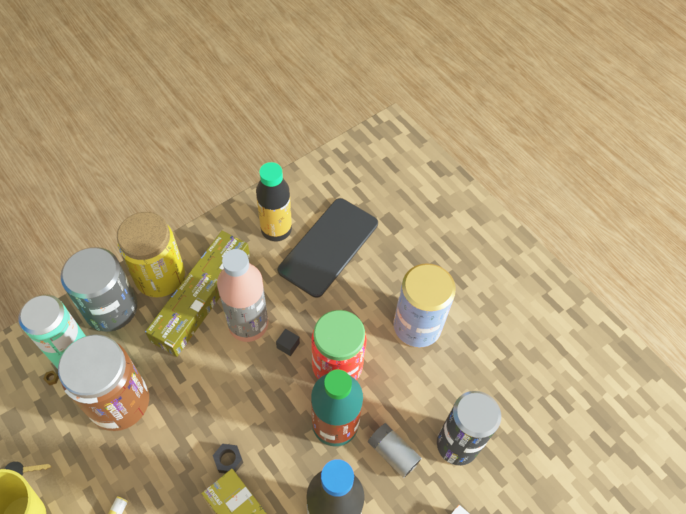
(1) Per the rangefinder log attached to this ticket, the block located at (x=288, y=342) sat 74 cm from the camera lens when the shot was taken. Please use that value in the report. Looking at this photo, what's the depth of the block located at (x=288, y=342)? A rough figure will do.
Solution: 74 cm
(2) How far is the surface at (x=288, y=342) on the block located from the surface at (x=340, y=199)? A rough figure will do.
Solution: 20 cm
